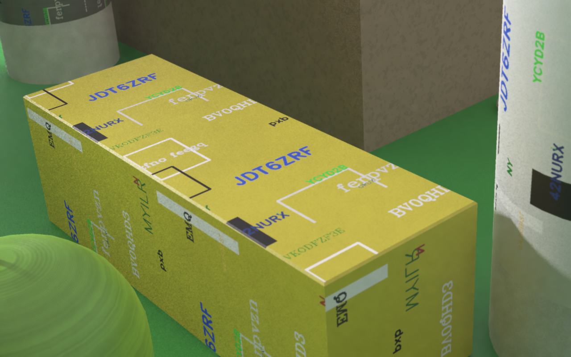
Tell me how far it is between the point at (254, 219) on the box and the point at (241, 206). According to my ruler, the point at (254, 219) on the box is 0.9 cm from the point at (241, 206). 0.9 cm
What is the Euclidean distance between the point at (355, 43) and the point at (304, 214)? about 15.6 cm
